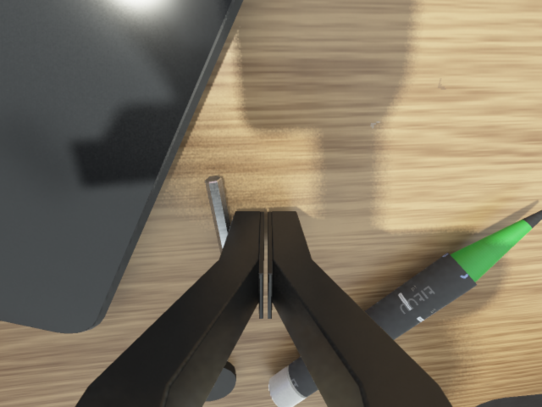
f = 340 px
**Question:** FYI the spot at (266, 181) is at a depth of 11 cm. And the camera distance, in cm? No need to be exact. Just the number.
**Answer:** 11

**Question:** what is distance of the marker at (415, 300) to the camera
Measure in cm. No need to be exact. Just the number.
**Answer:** 13

